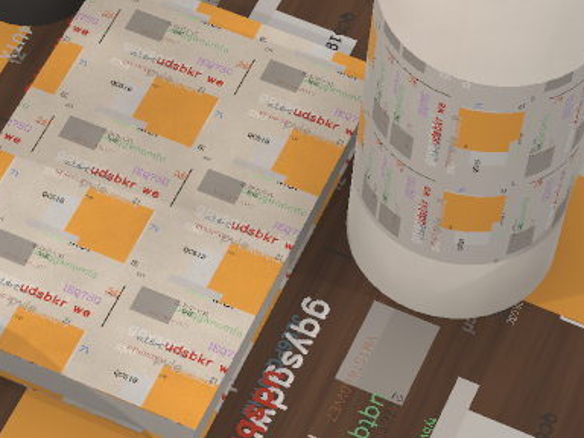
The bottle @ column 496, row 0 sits 79 cm from the camera.
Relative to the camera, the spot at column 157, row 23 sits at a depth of 101 cm.
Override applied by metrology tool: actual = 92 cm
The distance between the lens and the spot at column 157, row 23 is 92 cm.
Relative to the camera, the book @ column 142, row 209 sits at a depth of 87 cm.
